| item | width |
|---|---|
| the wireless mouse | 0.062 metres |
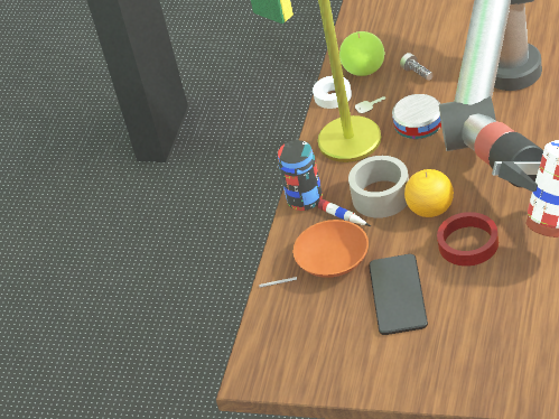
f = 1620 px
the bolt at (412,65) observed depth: 2.86 metres.
